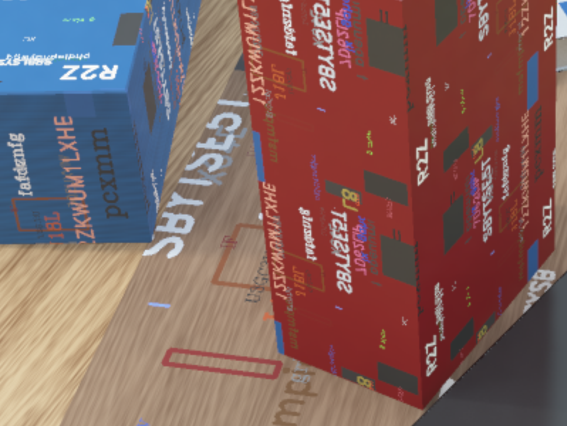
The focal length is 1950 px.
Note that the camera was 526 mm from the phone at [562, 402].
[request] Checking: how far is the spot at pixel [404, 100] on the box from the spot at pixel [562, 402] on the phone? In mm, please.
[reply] 107
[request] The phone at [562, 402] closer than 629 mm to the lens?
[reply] yep
